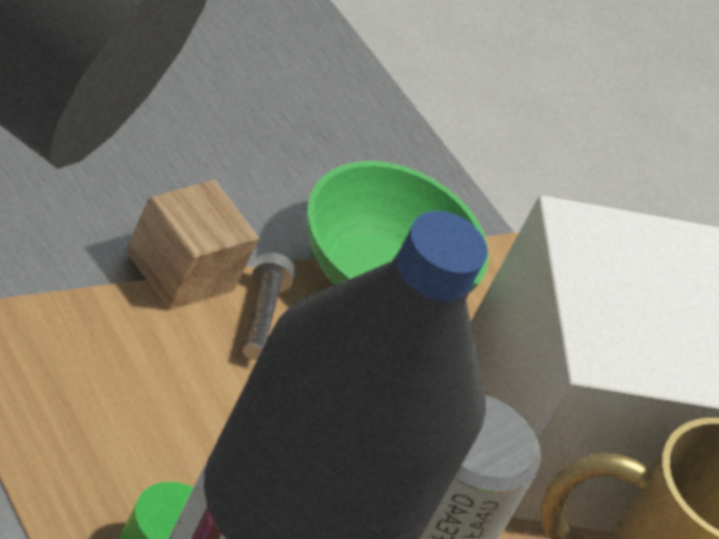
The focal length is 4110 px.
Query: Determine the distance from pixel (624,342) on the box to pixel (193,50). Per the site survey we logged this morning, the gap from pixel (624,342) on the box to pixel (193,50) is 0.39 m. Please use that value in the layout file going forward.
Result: 0.39 m
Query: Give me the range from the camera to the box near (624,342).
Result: 2.36 m
